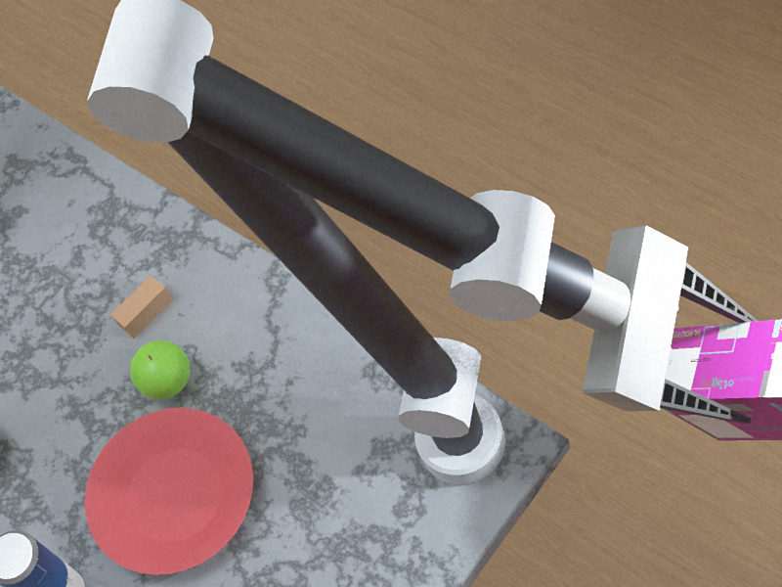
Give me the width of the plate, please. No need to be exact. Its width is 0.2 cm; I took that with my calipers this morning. 0.2 cm can't be right. It looks like about 0.2 meters.
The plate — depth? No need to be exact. 1.6 meters
